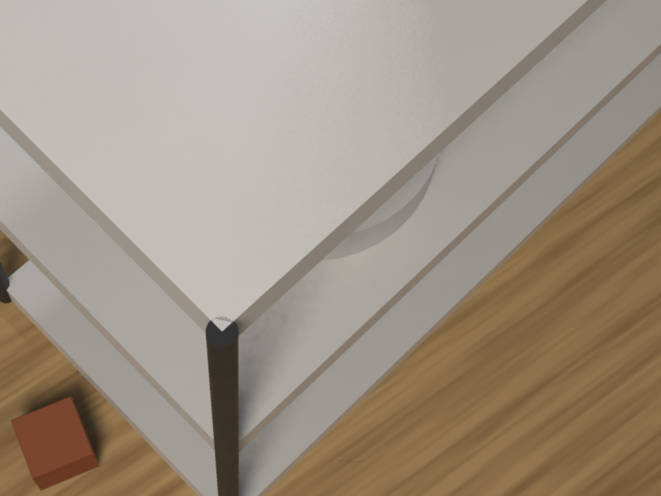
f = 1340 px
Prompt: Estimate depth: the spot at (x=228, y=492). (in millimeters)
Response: Around 539 mm.

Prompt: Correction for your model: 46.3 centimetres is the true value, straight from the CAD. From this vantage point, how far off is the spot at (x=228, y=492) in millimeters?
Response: It's 463 mm away.

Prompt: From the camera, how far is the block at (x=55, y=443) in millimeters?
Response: The depth is 537 mm.

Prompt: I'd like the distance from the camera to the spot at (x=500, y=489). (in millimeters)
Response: That's 568 mm.

